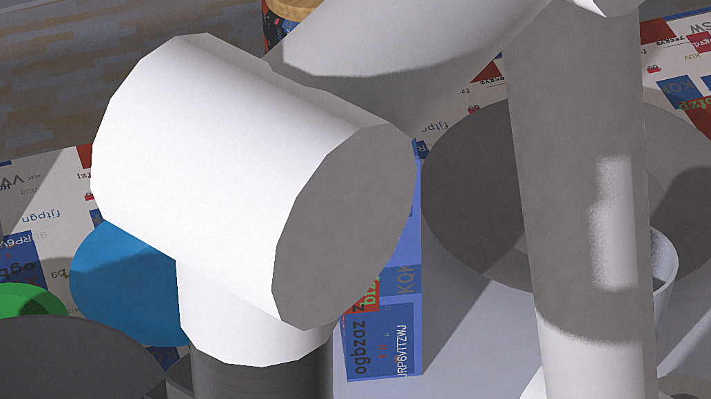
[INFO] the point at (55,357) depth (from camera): 1352 millimeters.
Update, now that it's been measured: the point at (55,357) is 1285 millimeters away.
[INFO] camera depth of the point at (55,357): 1285 millimeters.
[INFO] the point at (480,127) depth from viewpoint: 1541 millimeters.
